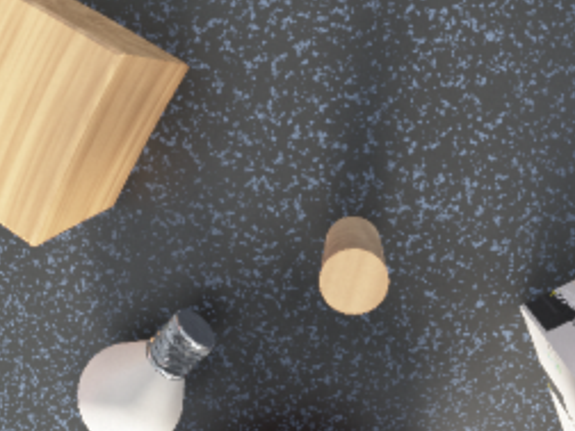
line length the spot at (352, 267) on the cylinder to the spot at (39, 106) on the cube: 9 cm
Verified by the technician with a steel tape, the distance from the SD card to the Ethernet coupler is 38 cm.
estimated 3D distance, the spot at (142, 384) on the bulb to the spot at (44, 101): 9 cm
